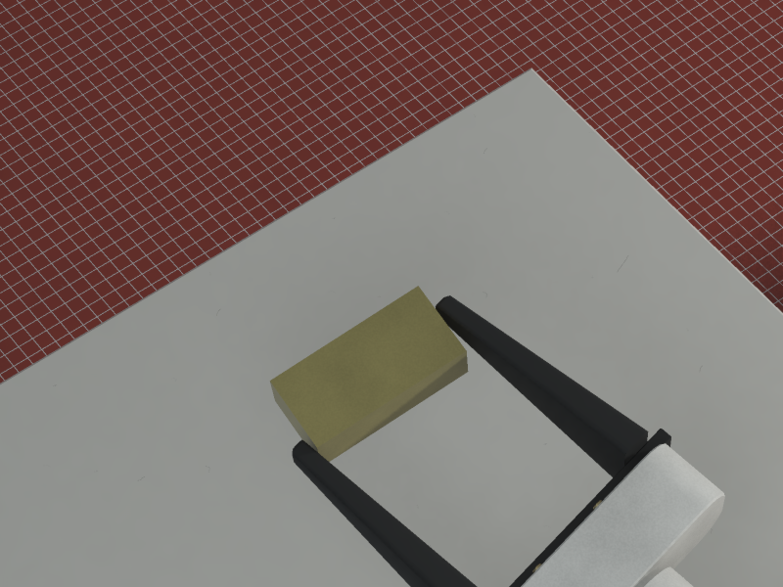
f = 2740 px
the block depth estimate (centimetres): 107.4
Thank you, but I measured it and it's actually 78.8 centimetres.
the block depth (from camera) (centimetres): 78.8
